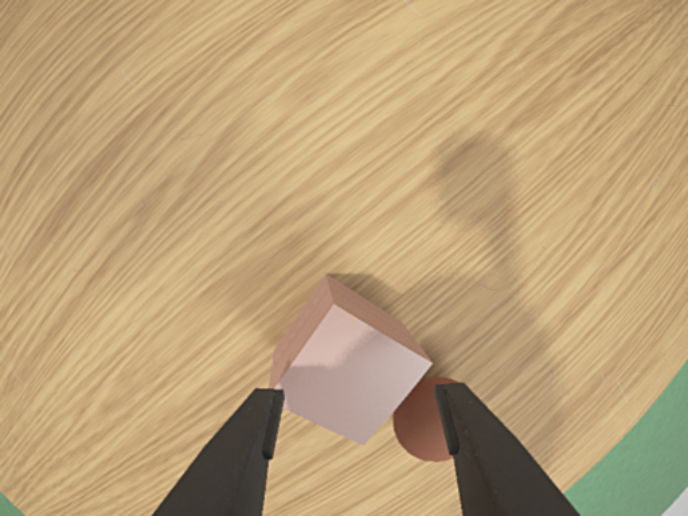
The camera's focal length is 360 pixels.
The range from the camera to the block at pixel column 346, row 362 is 0.12 metres.
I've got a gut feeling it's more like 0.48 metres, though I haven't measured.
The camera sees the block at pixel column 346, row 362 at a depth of 0.12 metres.
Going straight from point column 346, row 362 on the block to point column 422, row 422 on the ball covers 0.05 metres.
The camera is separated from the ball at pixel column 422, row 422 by 0.14 metres.
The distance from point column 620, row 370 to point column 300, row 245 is 0.24 metres.
